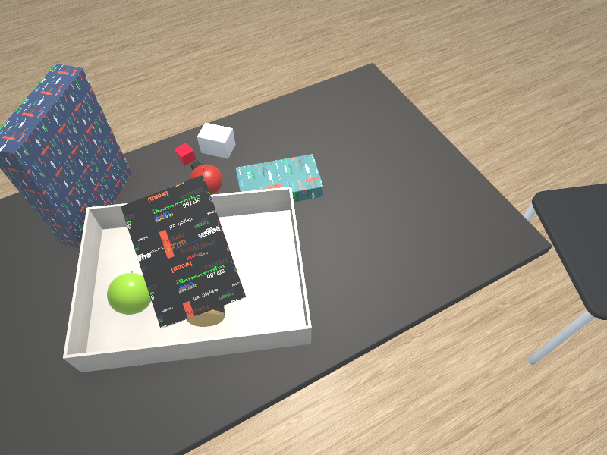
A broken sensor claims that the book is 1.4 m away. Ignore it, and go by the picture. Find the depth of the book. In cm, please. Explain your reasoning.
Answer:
Physical size ≈ 15.2 cm
Opposite edges: (140, 266), (224, 236)
Apparent size = √((224 − 140)² + (266 − 236)²) = 89 px
Focal length ≈ 470 px
Distance = focal length × physical size ÷ apparent size = 470 × 15.2 ÷ 89 = 80.3 cm
